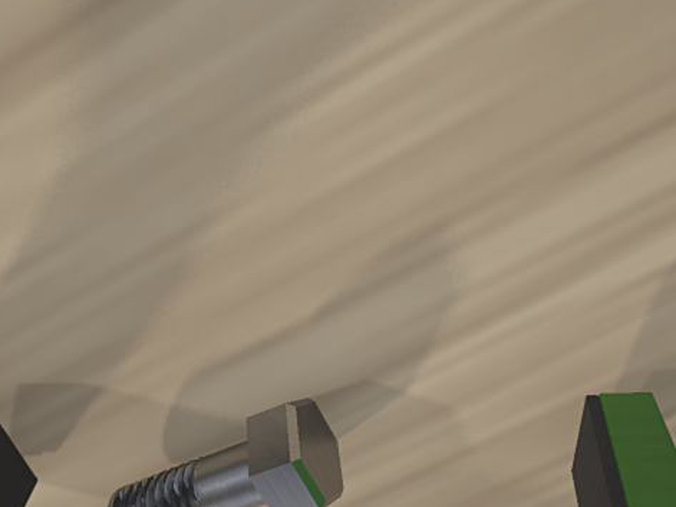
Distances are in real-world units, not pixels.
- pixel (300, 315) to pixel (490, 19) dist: 48 millimeters
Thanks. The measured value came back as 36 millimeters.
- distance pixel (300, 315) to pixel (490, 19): 36 millimeters
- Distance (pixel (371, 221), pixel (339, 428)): 26 millimeters
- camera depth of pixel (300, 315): 75 millimeters
